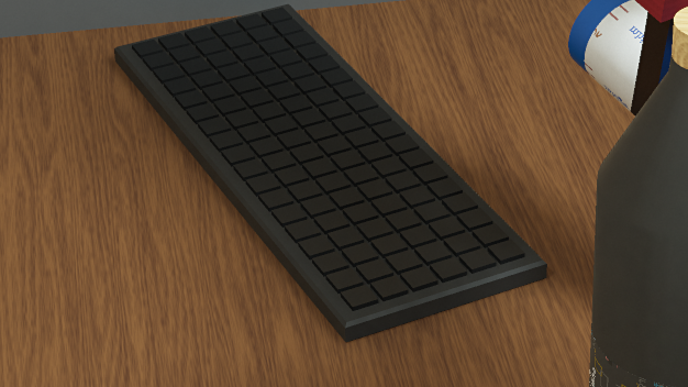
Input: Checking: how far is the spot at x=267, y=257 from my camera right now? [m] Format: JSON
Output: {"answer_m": 1.31}
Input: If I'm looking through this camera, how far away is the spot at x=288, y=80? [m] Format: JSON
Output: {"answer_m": 1.45}
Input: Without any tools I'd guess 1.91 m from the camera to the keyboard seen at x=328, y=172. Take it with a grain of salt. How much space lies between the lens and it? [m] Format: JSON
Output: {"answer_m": 1.35}
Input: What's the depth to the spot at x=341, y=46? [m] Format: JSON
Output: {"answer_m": 1.52}
